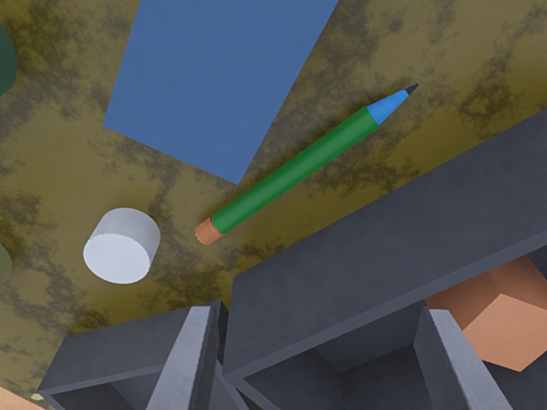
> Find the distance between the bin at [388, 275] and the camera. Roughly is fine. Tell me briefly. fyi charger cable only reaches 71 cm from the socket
18 cm from the camera.
